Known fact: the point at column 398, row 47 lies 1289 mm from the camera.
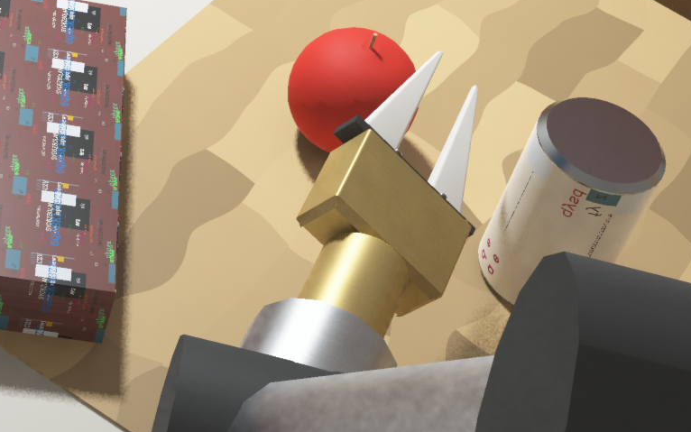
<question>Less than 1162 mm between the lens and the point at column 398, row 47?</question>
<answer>Nope.</answer>
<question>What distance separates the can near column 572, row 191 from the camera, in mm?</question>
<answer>Around 1179 mm.</answer>
